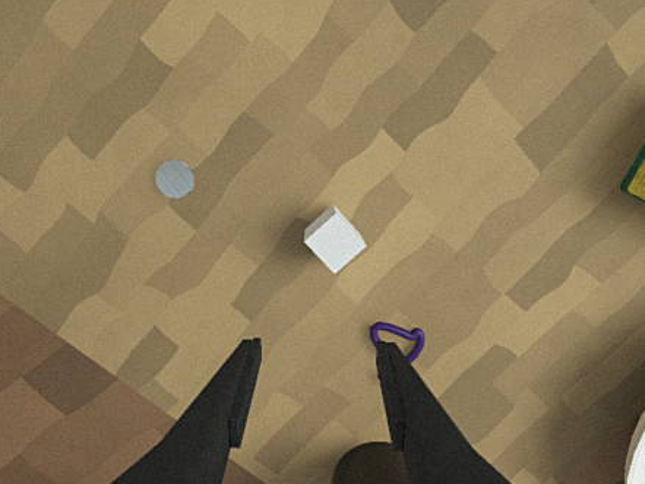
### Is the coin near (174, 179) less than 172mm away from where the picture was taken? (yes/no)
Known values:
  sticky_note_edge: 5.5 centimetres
No

